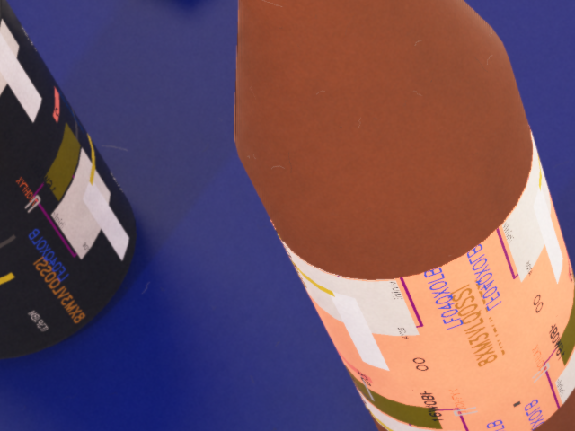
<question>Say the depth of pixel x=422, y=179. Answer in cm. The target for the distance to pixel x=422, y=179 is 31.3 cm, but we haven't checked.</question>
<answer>34 cm.</answer>
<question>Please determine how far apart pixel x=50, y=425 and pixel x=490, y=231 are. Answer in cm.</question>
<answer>19.7 cm.</answer>
